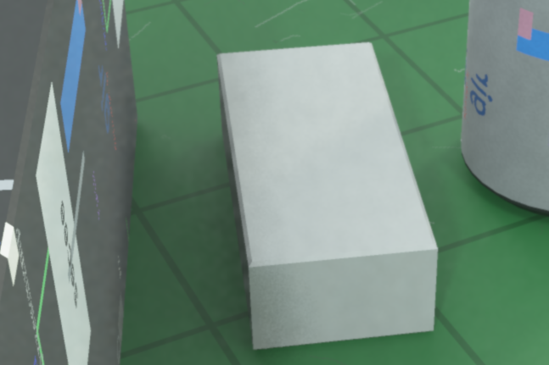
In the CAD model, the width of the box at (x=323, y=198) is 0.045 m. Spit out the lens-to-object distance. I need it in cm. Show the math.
Real span: about 4.5 cm (from the question)
Opposite edges: (232, 205), (414, 179)
Apparent span = sqrt((414 - 232)^2 + (205 - 179)^2) = 184 px
Focal length: about 1380 px
Distance from the camera = focal length * real span / apparent span = 1380 * 4.5 / 184 = 33.8 cm
